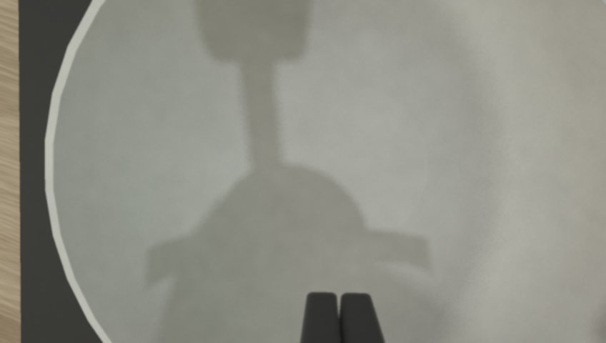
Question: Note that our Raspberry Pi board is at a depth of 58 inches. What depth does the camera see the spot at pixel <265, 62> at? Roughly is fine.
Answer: About 7 inches

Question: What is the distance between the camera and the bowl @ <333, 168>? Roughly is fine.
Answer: About 8 inches

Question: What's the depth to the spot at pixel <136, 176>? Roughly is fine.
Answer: About 7 inches

